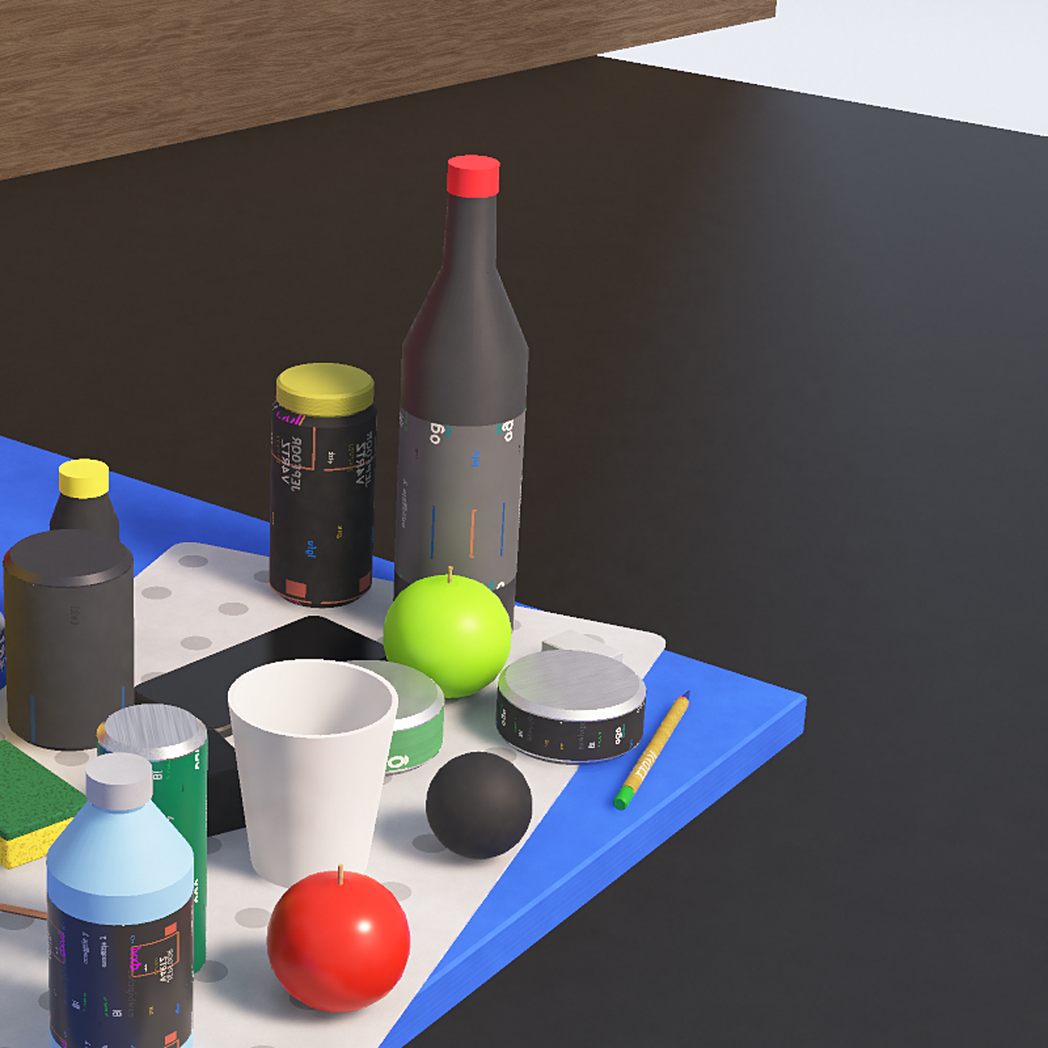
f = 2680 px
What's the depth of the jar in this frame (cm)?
167 cm
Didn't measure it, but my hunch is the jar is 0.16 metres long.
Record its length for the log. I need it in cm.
15 cm
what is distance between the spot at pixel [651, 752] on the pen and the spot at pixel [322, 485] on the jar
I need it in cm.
28 cm
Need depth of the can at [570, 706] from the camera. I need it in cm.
151 cm
